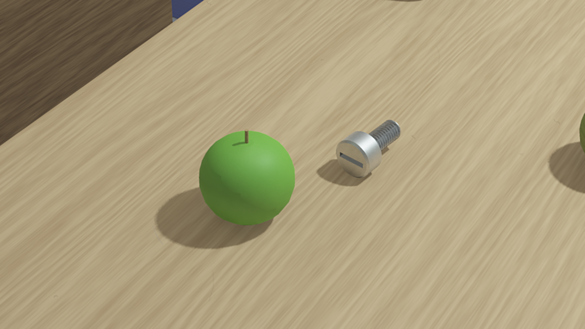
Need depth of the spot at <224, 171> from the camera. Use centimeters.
About 71.2 cm

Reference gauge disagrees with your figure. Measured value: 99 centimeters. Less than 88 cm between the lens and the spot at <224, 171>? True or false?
False

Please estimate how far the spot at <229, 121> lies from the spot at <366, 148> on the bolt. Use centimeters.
About 17.2 cm

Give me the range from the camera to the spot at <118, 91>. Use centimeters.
About 121.1 cm

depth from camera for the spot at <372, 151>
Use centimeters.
About 107.8 cm

